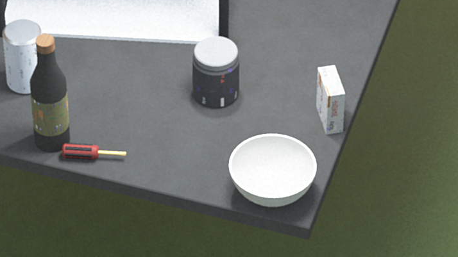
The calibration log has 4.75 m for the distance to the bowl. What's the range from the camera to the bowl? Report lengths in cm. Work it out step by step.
Depth ~ 475.0 cm (from the question)
There's nothing to calculate: the depth is 475.0 cm.
